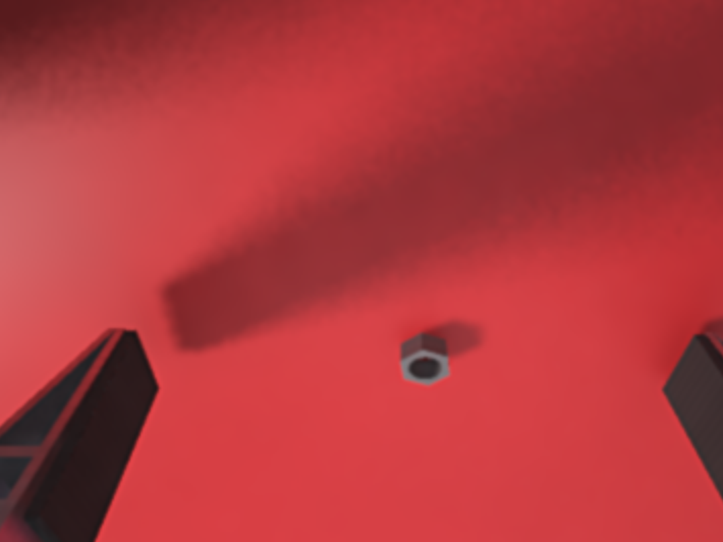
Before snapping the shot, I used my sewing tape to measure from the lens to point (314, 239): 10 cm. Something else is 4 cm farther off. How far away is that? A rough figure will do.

14 cm

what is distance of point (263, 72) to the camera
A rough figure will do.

8 cm

